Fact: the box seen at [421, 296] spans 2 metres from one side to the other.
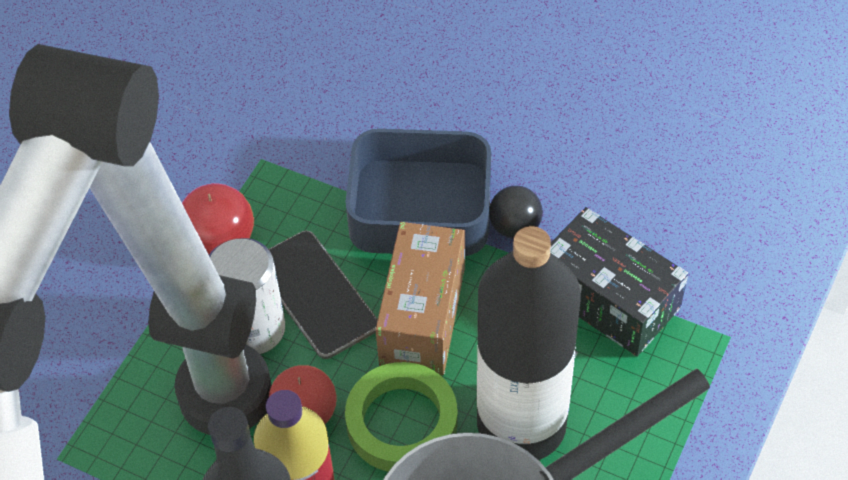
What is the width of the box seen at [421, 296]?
2 metres can't be right. It looks like about 0.07 metres.
